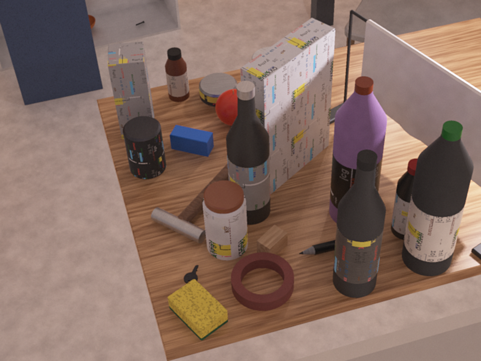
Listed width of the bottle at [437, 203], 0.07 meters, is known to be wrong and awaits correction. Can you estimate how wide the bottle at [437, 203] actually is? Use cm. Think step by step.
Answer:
Distance ≈ 129.9 cm
Opposite edges: (411, 191), (465, 204)
Size in the image = √((465 − 411)² + (204 − 191)²) = 56 px
Focal length ≈ 800 px
True size = distance × size in the image ÷ focal length = 129.9 × 56 ÷ 800 = 9.1 cm
